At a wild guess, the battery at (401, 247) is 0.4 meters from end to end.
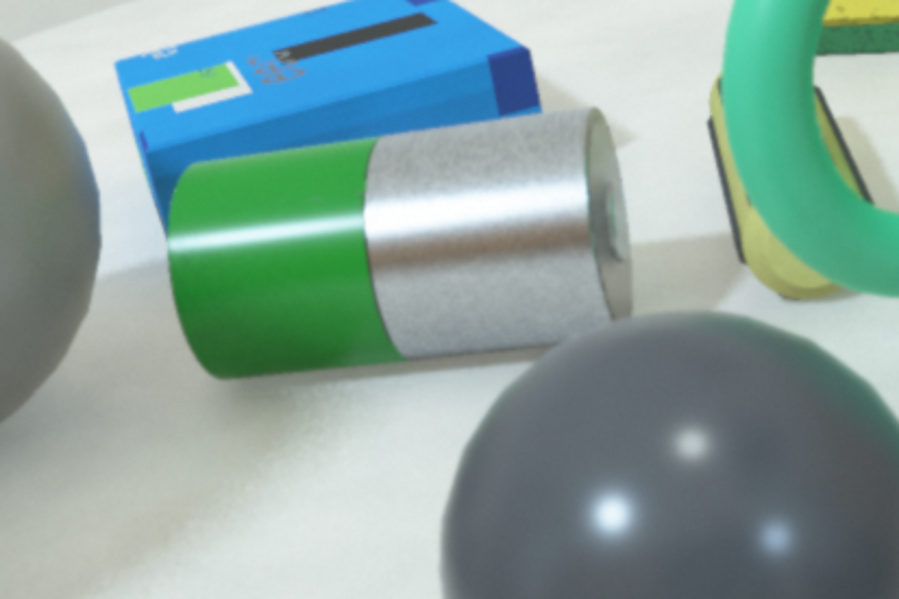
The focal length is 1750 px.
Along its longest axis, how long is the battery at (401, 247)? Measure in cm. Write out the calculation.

Distance from the camera ≈ 24.6 cm
Endpoints: (170, 283), (627, 218)
Size in pixels = √((627 − 170)² + (283 − 218)²) = 462 px
True size = distance from the camera × size in pixels / focal length = 24.6 × 462 / 1750 = 6.5 cm
